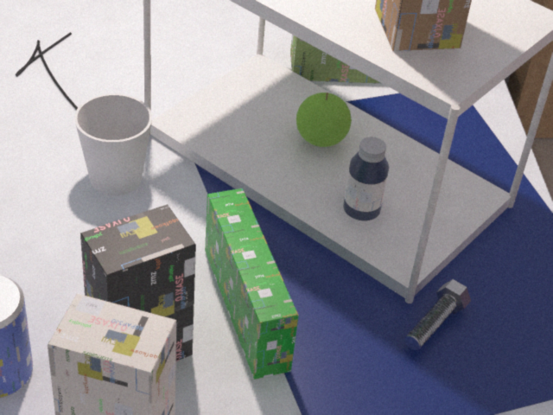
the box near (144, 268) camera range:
99.2 cm.
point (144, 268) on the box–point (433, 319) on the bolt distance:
33.6 cm.
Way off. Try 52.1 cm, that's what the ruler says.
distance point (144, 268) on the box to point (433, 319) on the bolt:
52.1 cm.
